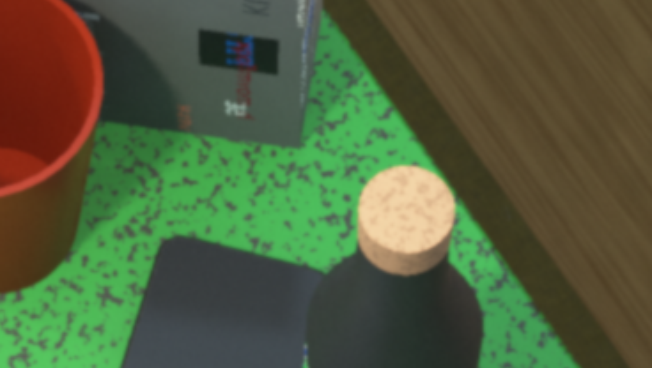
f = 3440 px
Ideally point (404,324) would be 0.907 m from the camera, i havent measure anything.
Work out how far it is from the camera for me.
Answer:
1.119 m.
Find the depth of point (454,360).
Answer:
I'd estimate 1.144 m.
